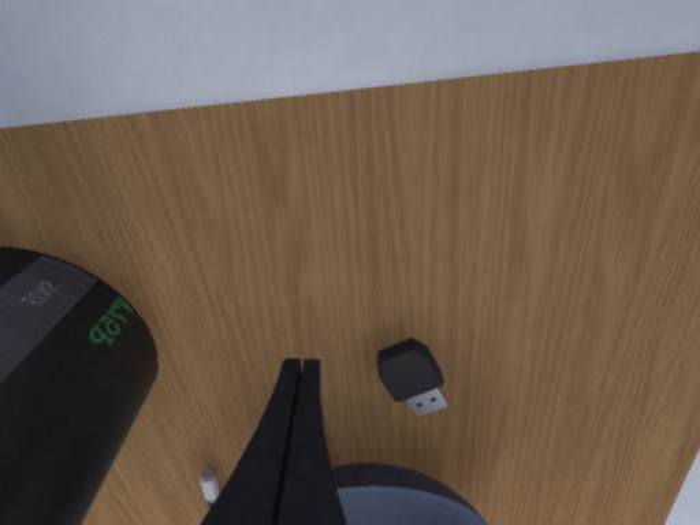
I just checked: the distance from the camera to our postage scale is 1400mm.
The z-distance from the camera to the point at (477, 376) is 154mm.
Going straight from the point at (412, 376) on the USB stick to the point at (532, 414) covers 59mm.
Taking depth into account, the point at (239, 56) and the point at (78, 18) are 37mm apart.
